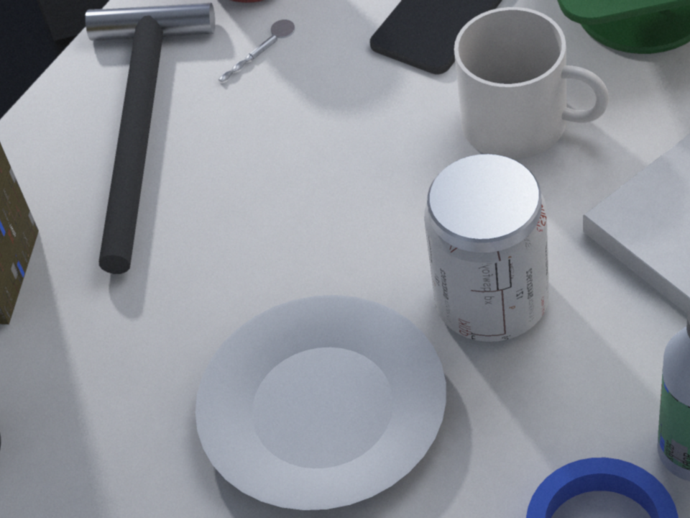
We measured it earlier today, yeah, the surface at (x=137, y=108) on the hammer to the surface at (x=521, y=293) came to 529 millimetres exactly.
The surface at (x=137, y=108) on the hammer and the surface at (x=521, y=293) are 529 millimetres apart.
